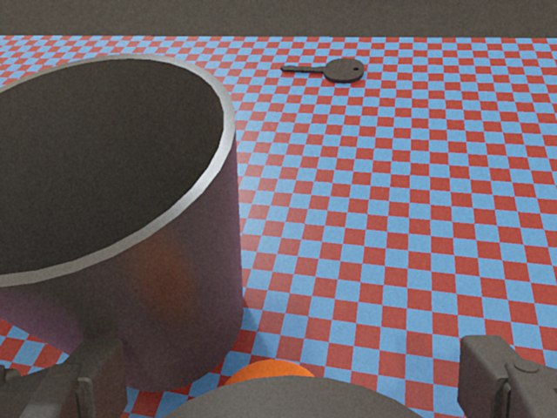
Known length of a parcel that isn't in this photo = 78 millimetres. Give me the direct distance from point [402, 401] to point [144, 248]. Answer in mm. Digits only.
113
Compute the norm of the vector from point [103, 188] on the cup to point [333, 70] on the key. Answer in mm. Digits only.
184
